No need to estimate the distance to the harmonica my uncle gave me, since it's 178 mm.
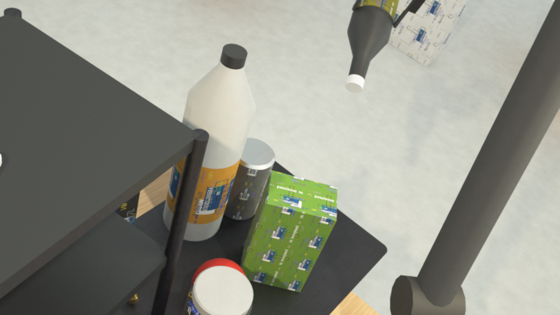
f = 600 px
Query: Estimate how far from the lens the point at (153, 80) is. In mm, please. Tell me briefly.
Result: Approximately 2609 mm.
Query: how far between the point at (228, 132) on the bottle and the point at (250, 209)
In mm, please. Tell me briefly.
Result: 214 mm
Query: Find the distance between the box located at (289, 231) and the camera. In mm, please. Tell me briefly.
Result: Depth: 783 mm.
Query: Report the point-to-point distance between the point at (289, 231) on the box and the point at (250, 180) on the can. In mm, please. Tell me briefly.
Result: About 122 mm apart.
